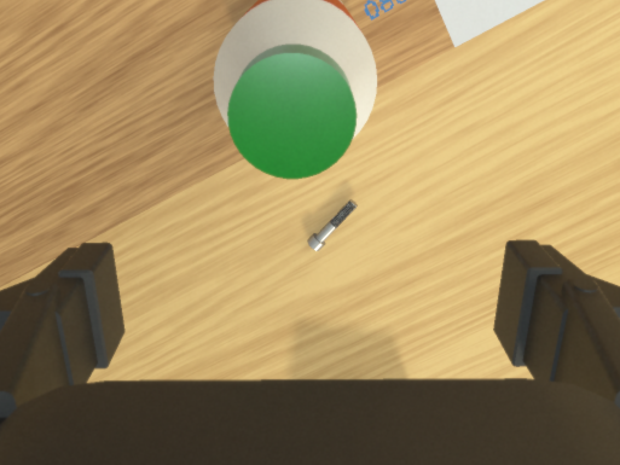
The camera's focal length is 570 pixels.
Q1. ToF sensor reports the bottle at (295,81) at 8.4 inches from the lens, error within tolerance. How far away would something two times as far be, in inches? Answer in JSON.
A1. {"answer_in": 16.8}

